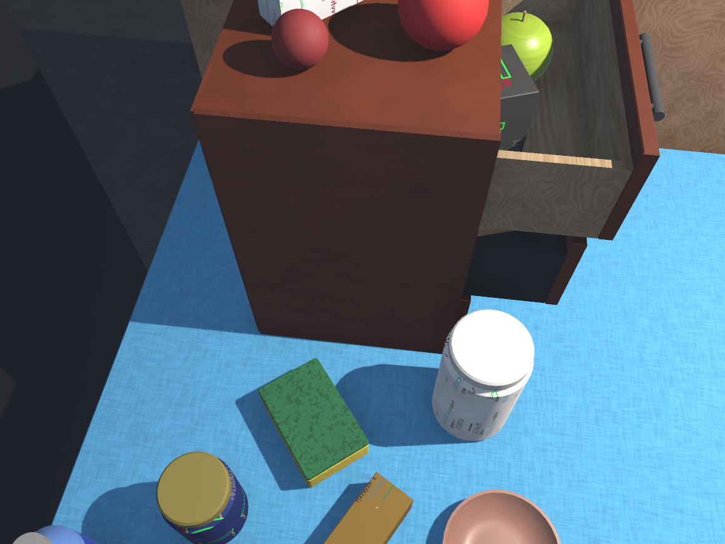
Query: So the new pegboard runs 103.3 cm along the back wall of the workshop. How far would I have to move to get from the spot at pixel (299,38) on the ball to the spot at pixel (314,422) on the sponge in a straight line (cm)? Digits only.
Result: 38.3
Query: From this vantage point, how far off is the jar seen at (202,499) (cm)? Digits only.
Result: 55.4
